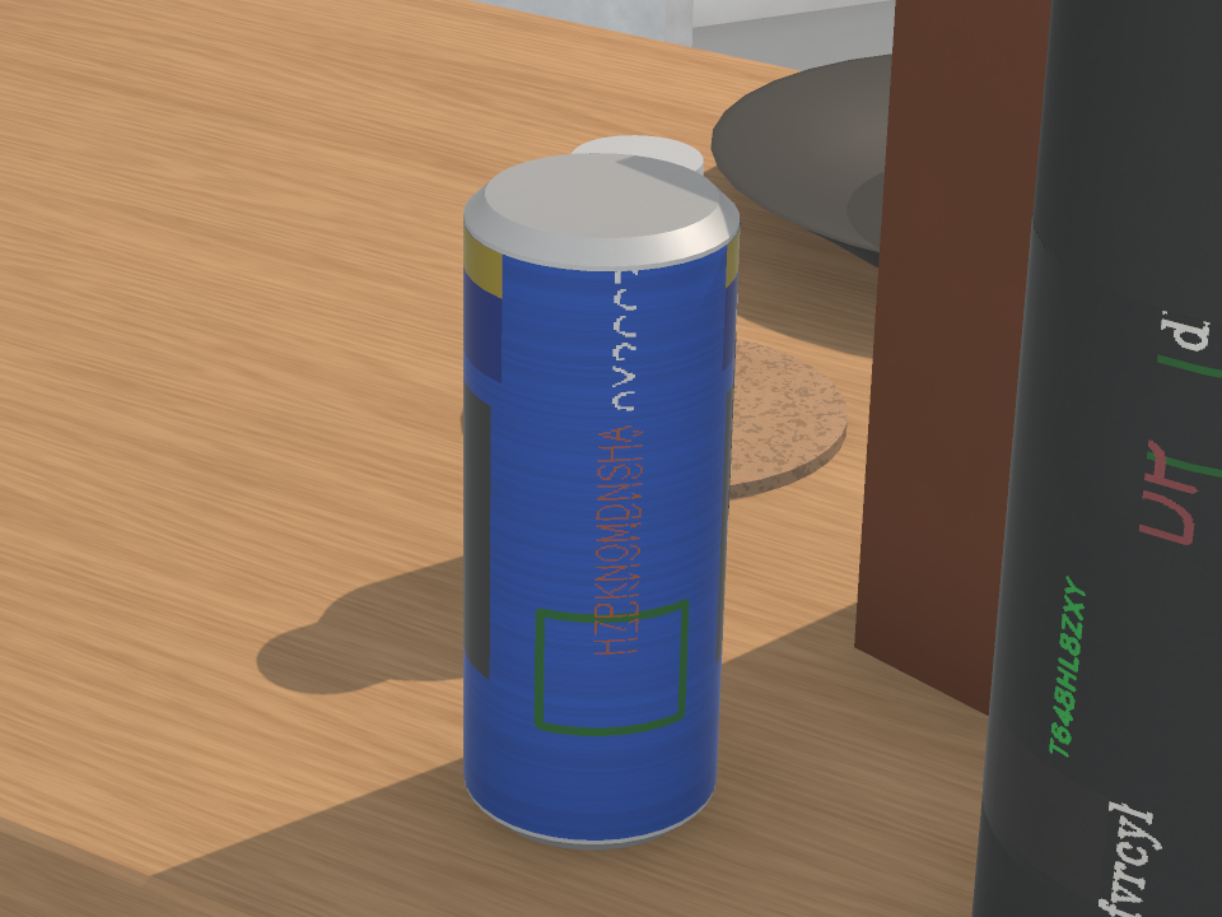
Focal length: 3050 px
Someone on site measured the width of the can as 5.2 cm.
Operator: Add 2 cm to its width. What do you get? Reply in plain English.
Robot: That comes to 7.2 cm.
